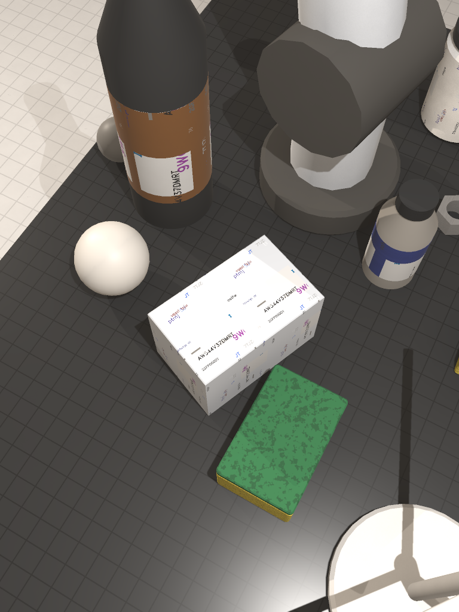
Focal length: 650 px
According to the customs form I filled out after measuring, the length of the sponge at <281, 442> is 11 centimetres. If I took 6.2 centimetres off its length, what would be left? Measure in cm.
4.8 centimetres
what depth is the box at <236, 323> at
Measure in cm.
52.6 centimetres
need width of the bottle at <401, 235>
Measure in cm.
5 centimetres
